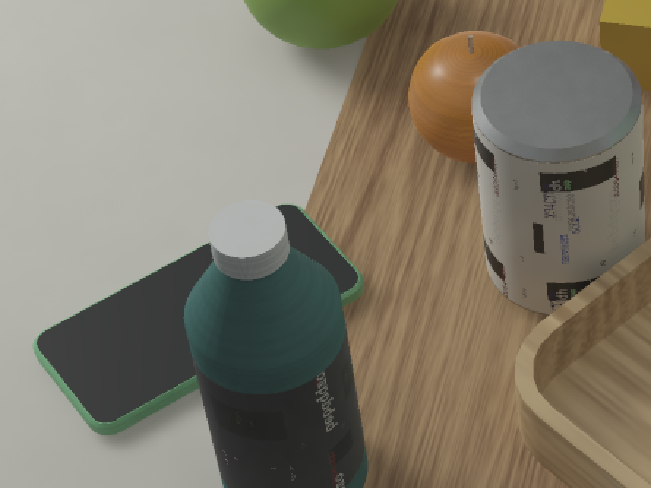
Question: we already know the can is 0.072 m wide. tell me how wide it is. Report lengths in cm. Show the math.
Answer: Actual span ≈ 7.2 cm (your figure)
There's nothing to calculate: the width is 7.2 cm.
